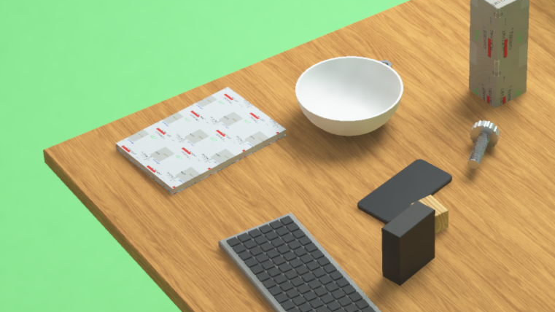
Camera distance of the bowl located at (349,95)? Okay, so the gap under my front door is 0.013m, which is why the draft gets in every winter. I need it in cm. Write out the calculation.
Actual size ~ 17.5 cm
Endpoints: (296, 96), (401, 96)
Size in pixels = 401 - 296 = 105 px
Focal length ~ 2090 px
Depth = focal length * actual size / size in pixels = 2090 * 17.5 / 105 = 348.3 cm
